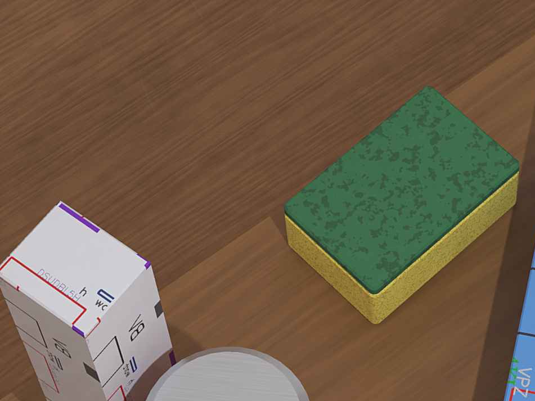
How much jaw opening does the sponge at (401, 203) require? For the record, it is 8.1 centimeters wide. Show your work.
Physical size = 8.1 cm (as stated)
Answer: 8.1 cm
